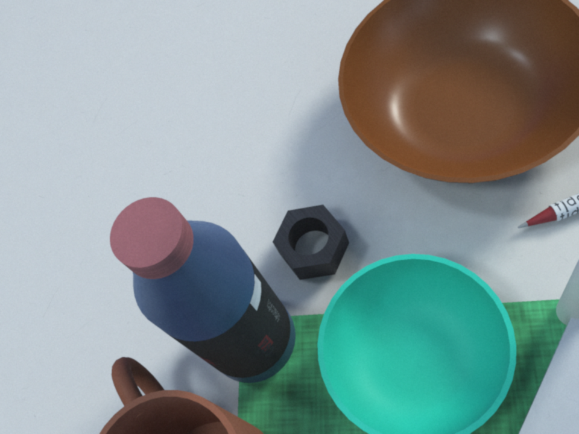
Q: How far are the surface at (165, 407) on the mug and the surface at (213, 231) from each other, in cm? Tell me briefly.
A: roughly 9.9 centimetres
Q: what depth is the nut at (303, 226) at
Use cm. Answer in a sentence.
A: It's about 41.5 centimetres away.
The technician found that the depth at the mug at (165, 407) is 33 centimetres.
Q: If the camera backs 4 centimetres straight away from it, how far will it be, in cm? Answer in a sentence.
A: It works out to 37 centimetres.
